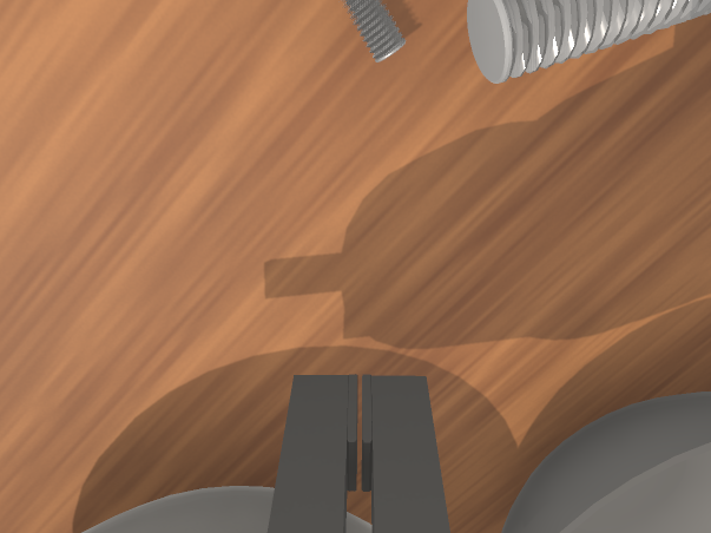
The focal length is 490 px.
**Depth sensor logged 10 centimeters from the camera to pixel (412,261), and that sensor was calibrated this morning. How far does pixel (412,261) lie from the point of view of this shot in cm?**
10 cm

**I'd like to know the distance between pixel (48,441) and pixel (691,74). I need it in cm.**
~15 cm

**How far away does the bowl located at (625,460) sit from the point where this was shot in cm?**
~9.3 cm

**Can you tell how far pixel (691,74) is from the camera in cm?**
~9.2 cm

